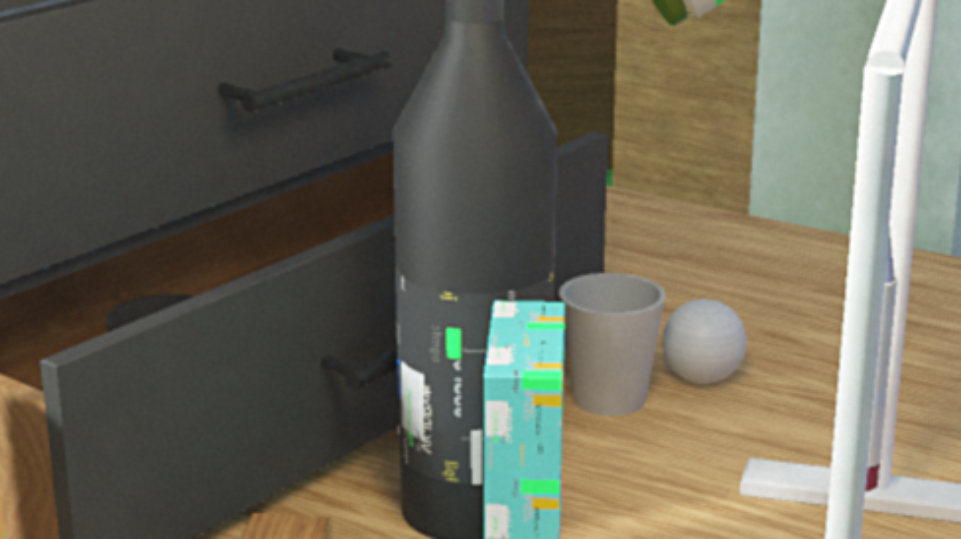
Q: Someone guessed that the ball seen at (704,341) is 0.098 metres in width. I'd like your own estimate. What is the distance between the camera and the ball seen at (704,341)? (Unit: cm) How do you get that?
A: Real size ≈ 5.5 cm
Endpoints: (662, 341), (745, 341)
Size in pixels = 745 − 662 = 83 px
Focal length ≈ 1870 px
Depth = focal length × real size / size in pixels = 1870 × 5.5 / 83 = 123.9 cm
